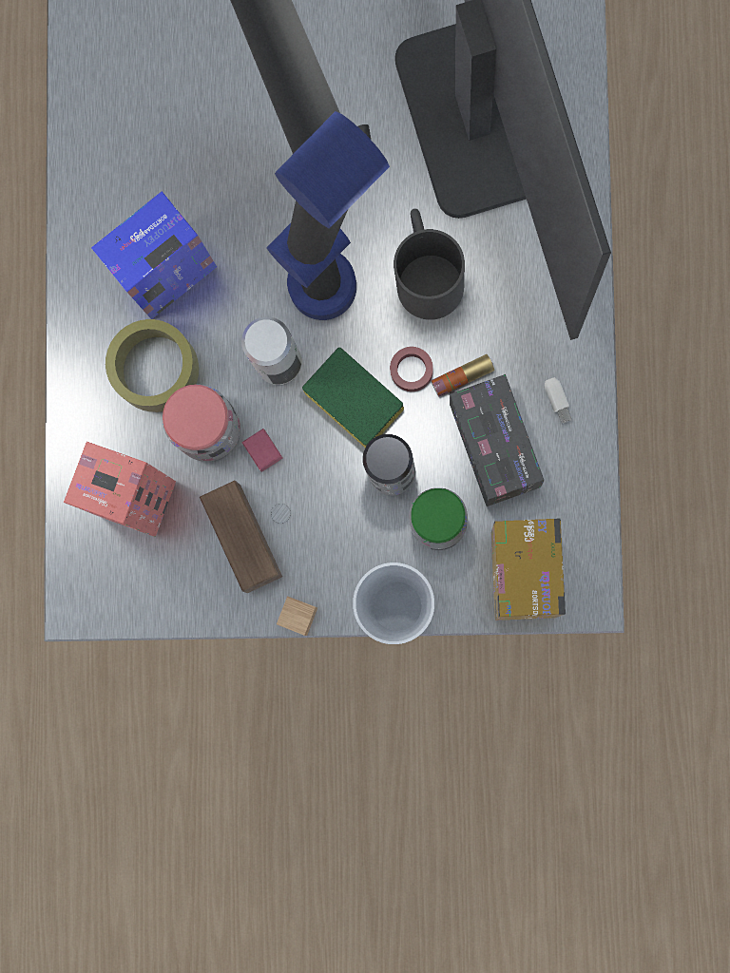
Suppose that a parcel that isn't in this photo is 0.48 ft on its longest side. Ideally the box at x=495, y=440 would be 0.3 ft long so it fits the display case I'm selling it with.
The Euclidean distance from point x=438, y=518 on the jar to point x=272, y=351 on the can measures 0.8 ft.
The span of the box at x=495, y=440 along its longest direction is 0.4 ft.
